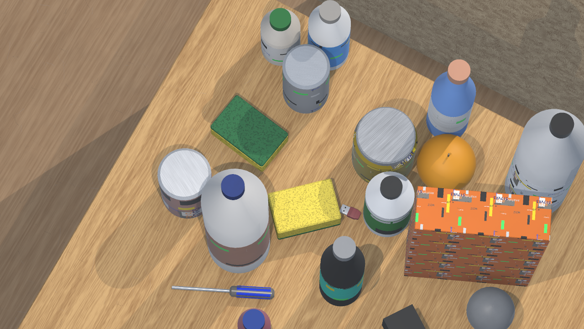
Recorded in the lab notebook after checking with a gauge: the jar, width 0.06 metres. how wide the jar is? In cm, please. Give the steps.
Real span ≈ 6.0 cm (as stated)
There's nothing to calculate: the width is 6.0 cm.
